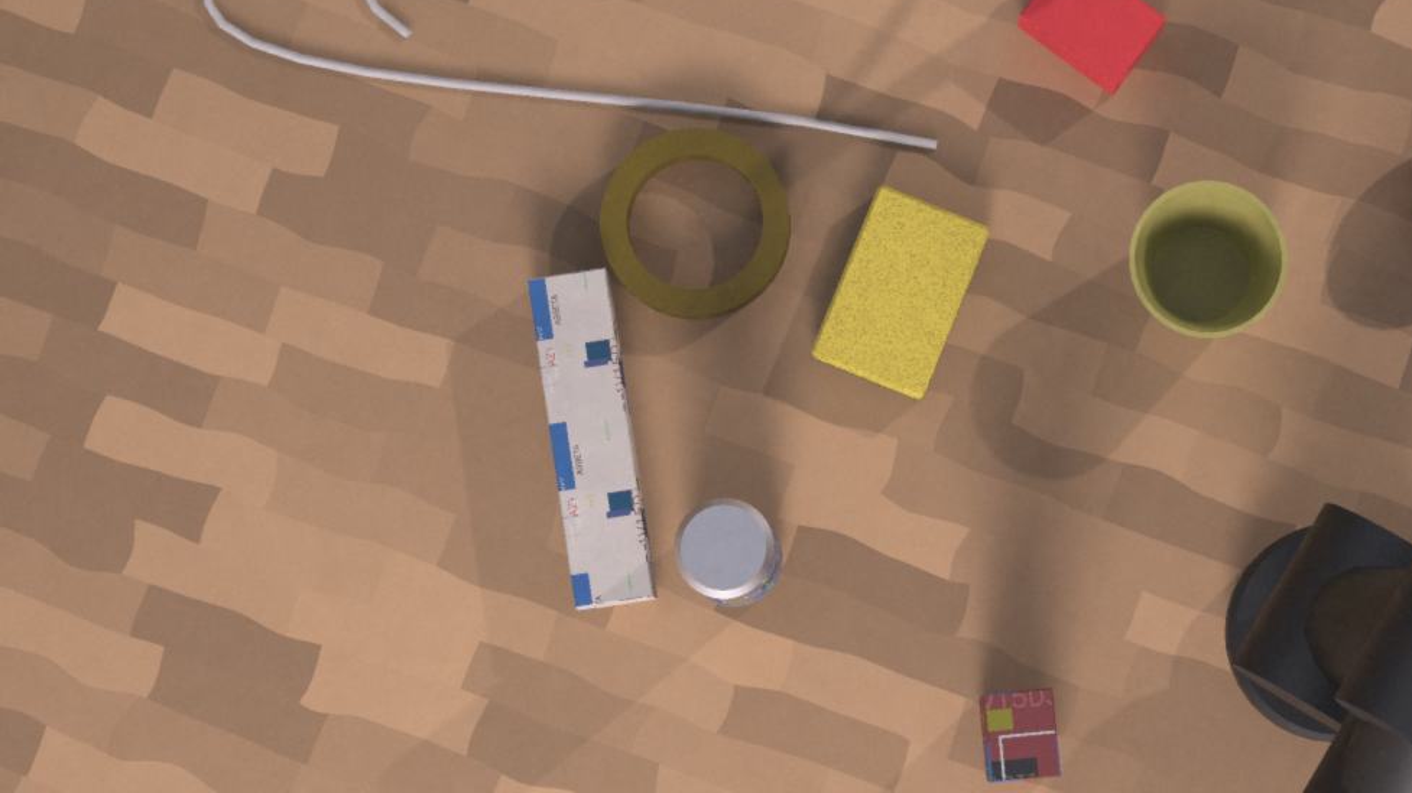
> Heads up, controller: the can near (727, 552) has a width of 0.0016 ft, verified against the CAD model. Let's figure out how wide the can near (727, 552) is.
It looks closer to 0.2 ft, so I'd double-check that 0.0016 ft.
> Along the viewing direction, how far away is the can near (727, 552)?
7.3 ft
